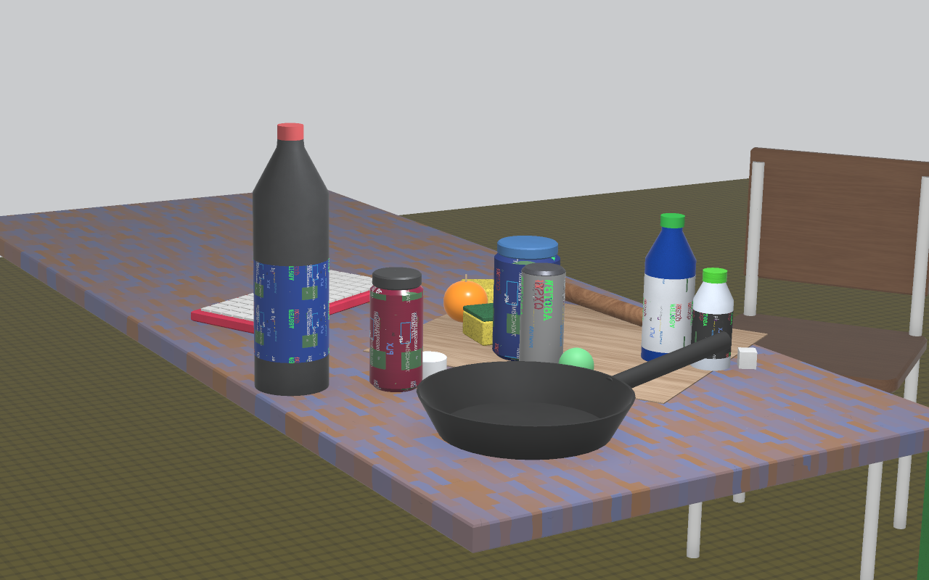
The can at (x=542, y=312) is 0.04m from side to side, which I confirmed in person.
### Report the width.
0.04m

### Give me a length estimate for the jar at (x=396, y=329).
0.11m

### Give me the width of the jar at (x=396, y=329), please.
0.05m

